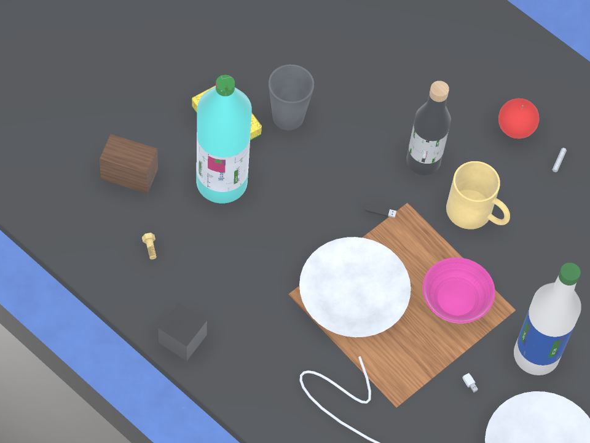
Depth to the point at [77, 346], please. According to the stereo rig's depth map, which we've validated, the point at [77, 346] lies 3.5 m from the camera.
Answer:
That's 3.5 m.
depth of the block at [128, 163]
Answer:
The camera is 2.74 m from the block at [128, 163].
